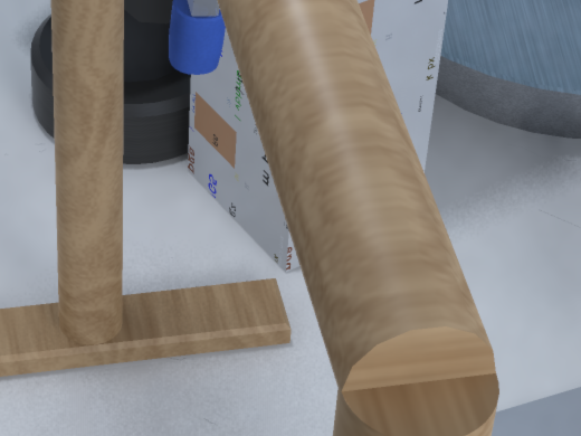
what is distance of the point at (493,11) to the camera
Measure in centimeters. Roughly 103.3cm
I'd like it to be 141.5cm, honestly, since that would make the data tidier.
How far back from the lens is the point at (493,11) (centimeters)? Roughly 103.3cm
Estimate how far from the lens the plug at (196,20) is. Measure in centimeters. Roughly 51.4cm
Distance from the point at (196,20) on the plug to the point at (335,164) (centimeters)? Roughly 16.2cm
